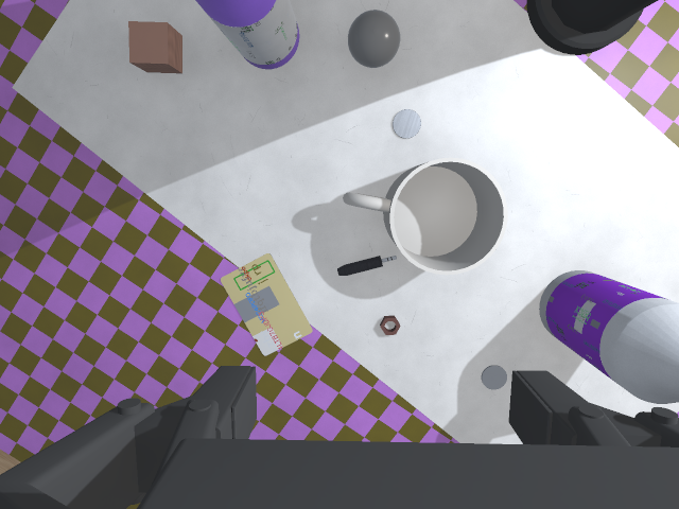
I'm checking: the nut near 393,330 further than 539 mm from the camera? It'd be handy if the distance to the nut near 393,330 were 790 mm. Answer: Nope.
